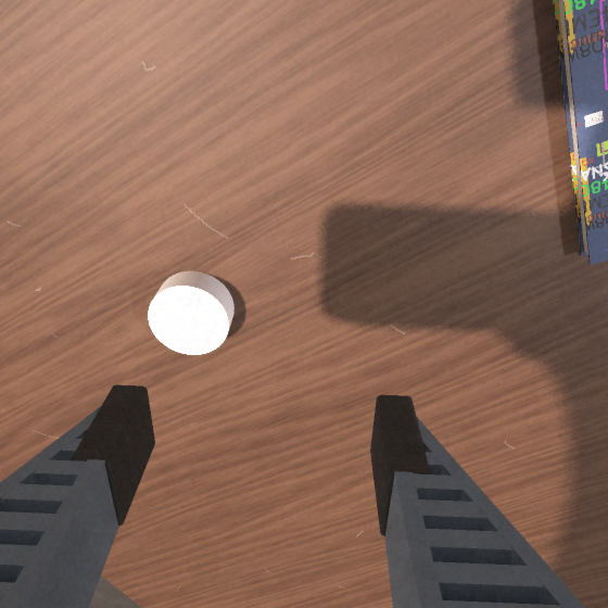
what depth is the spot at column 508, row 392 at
0.265 m
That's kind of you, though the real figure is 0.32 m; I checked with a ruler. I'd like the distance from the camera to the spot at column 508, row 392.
0.32 m
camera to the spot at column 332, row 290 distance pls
0.29 m
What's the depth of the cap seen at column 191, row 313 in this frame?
0.281 m
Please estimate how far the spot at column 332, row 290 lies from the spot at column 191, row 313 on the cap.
0.08 m
